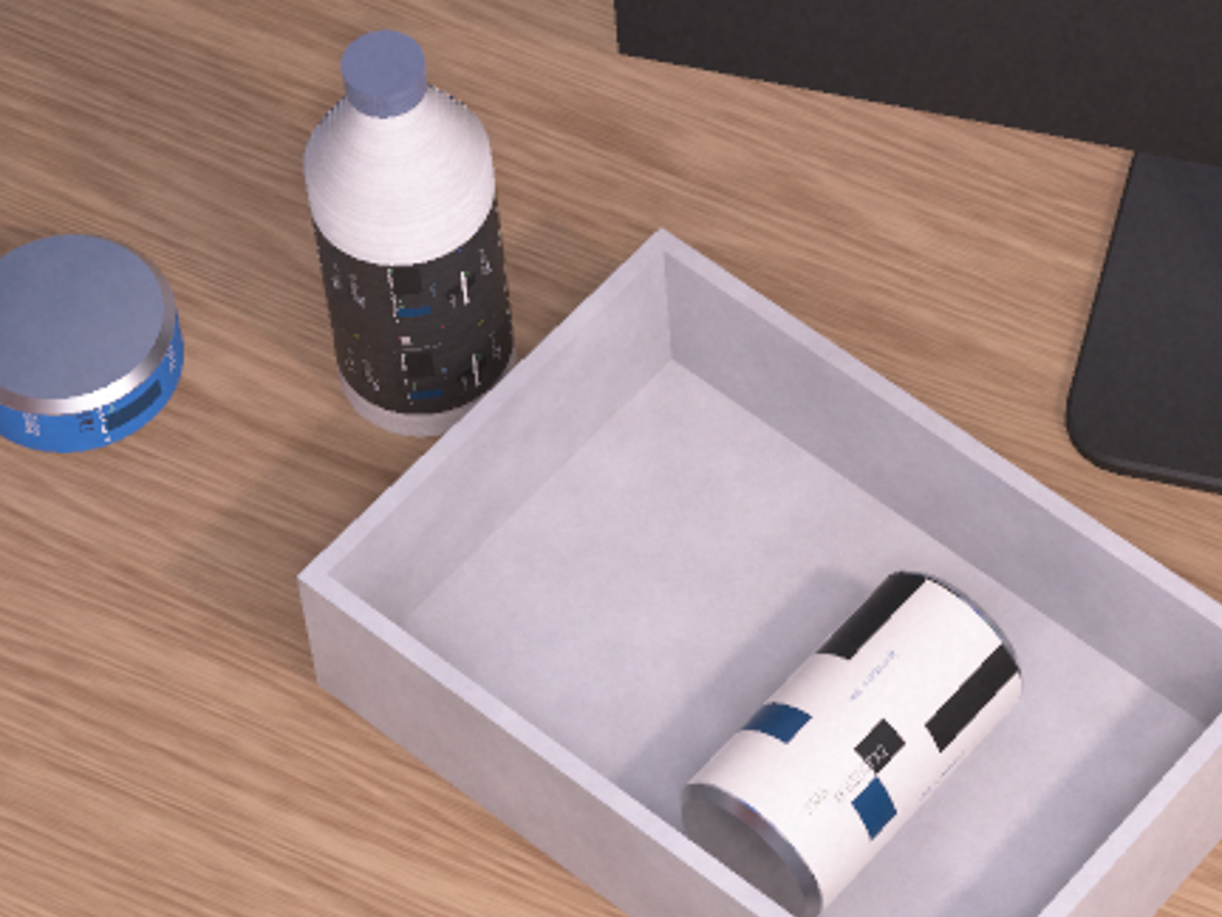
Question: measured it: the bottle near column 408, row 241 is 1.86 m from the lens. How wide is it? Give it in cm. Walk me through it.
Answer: Depth ~ 186.0 cm (your figure)
Edges: (316, 248), (498, 218)
Size in pixels = sqrt((498 - 316)**2 + (248 - 218)**2) = 184 px
Focal length ~ 5060 px
True size = depth * size in pixels / focal length = 186.0 * 184 / 5060 = 6.8 cm
